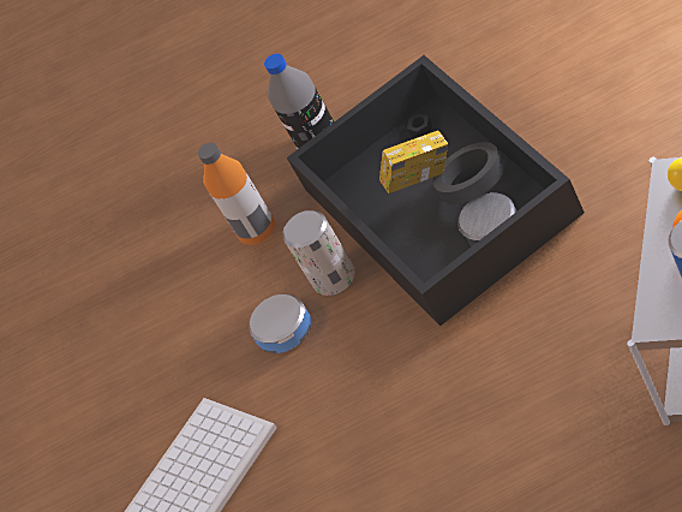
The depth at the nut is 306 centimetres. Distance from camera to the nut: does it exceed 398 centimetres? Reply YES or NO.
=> NO
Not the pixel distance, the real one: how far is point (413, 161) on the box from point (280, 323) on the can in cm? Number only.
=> 30
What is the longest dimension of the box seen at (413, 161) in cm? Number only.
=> 10
